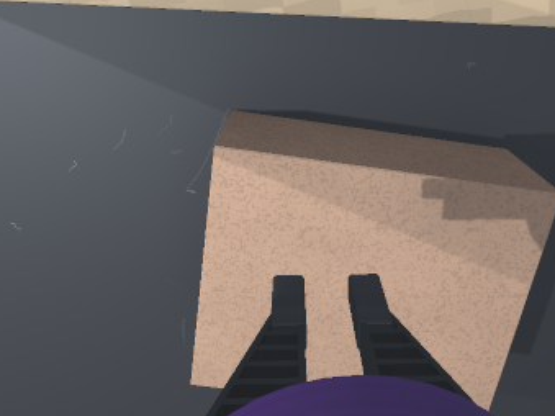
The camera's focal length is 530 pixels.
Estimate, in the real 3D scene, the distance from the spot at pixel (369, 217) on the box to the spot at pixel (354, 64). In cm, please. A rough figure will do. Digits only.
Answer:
9
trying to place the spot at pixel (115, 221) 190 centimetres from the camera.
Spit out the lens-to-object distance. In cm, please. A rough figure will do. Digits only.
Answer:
34
